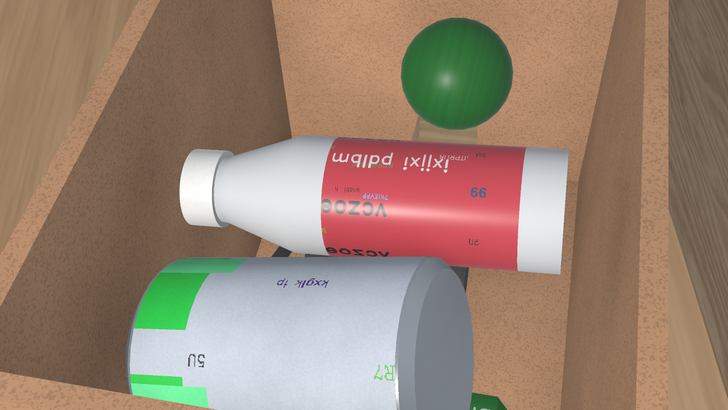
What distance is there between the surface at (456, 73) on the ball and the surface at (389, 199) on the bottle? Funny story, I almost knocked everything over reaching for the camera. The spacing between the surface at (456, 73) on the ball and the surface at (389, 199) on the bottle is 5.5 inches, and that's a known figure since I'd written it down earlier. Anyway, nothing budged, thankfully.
5.5 inches.

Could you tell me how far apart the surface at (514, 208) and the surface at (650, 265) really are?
2.2 inches.

